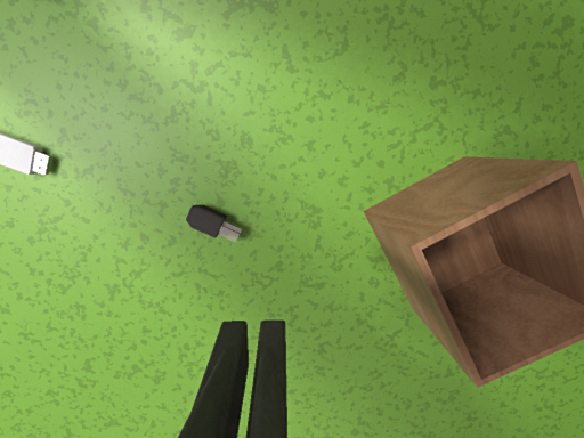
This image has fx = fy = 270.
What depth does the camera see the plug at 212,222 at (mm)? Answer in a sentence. The depth at the plug at 212,222 is 202 mm.
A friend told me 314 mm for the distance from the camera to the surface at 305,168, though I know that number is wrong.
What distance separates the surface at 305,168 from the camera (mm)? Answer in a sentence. The camera sees the surface at 305,168 at a depth of 208 mm.
